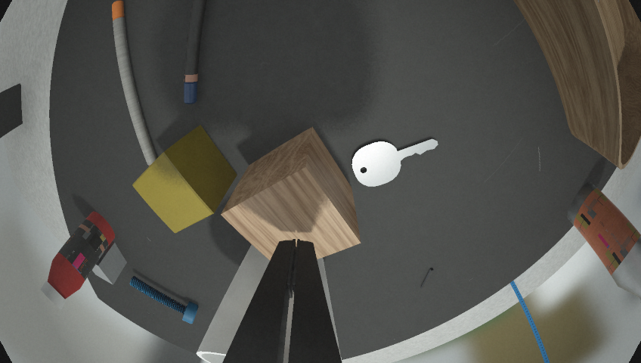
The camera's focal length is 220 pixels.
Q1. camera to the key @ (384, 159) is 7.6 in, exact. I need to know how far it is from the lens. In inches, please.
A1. 7.6 in

